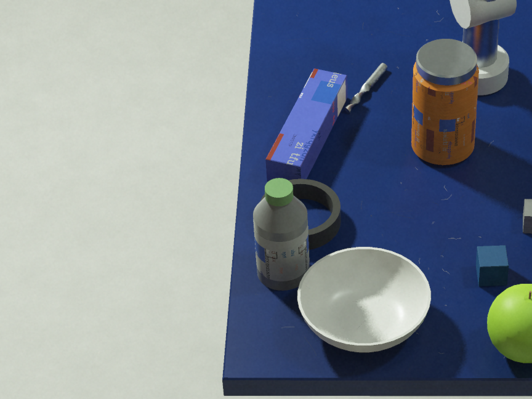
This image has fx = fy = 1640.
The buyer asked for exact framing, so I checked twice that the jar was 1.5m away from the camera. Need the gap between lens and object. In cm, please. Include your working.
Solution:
Depth ≈ 150.0 cm (your figure)
Answer: 150.0 cm
